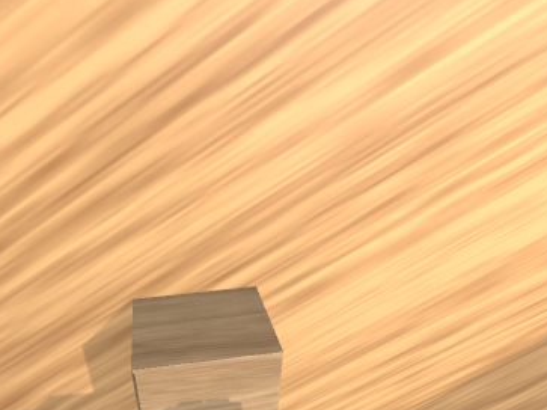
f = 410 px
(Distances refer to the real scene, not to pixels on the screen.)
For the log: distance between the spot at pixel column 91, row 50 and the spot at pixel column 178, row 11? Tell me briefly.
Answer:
Straight line: 29 millimeters.
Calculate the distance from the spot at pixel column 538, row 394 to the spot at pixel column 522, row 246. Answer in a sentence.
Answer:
I get 123 millimeters.
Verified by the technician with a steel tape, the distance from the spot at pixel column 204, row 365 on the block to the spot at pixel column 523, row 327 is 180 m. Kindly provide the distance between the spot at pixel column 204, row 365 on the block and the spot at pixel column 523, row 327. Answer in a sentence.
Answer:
About 185 millimeters, going by the photo. Is 180 m a typo?
